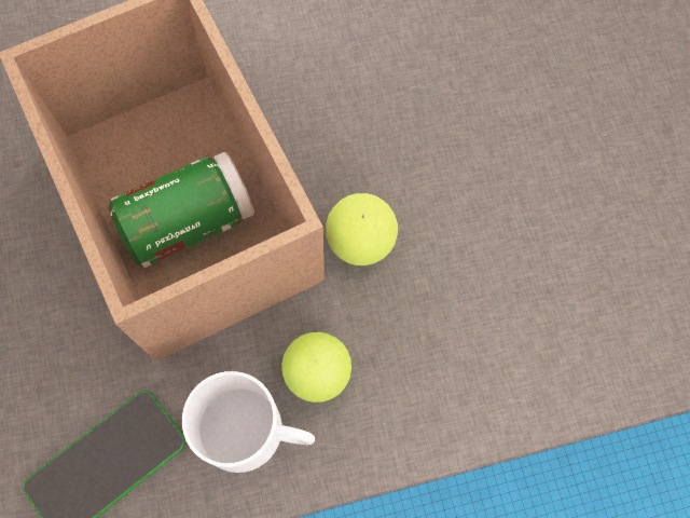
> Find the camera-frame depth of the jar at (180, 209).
Close to 820 mm.
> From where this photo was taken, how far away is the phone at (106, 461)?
812 mm from the camera.
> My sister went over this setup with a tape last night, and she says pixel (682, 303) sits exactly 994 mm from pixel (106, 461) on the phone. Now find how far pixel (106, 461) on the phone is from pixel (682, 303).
That's given as 994 mm.
